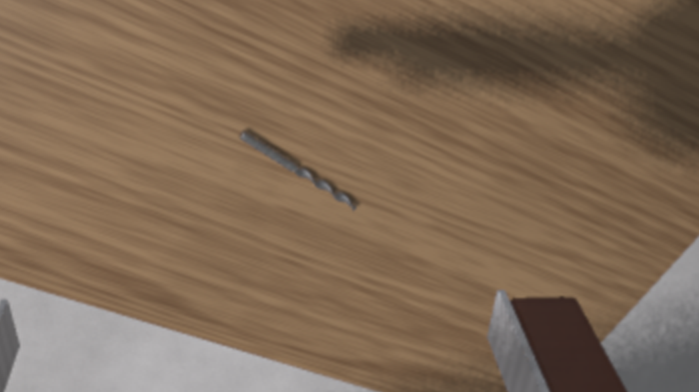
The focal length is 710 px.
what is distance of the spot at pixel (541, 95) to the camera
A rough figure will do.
0.25 metres.

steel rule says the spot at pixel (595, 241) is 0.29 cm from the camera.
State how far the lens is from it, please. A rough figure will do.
That 0.29 cm doesn't fit this picture. I'd estimate 0.29 metres.

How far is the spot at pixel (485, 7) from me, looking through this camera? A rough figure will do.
Somewhere near 0.23 metres.

